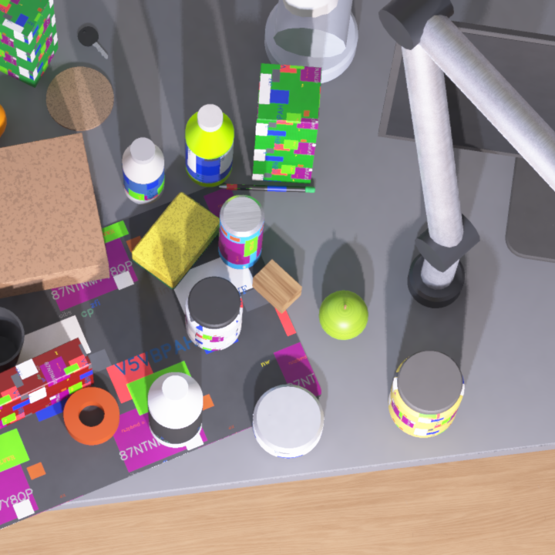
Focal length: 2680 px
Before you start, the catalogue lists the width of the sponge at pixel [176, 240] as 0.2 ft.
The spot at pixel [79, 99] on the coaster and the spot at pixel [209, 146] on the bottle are 0.7 ft apart.
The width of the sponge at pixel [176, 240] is 0.2 ft.
